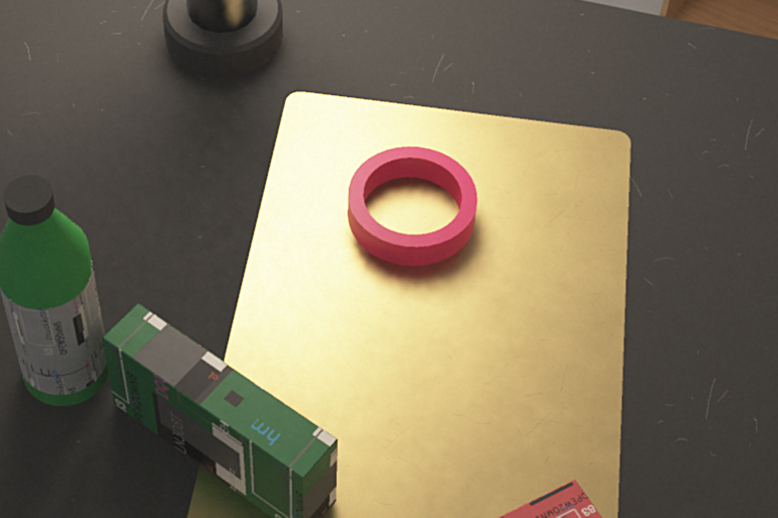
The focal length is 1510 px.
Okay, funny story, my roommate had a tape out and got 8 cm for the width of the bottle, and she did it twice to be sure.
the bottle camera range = 128 cm
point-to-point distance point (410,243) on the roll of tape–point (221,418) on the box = 31 cm
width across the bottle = 8 cm
